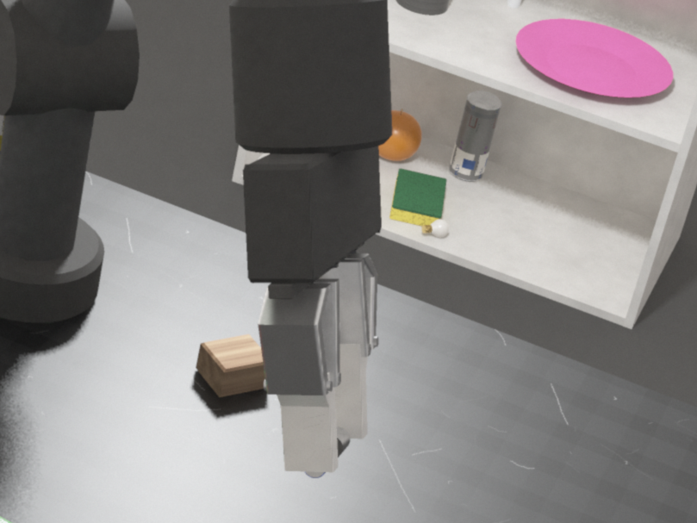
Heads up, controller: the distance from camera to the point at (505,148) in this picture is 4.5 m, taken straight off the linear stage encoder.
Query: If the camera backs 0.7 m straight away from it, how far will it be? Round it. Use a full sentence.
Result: That would be 5.2 m.
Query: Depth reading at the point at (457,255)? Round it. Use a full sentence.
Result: The z-distance from the camera to the point at (457,255) is 4.19 m.
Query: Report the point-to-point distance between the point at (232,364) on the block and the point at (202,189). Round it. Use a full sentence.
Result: The point at (232,364) on the block and the point at (202,189) are 2.6 m apart.
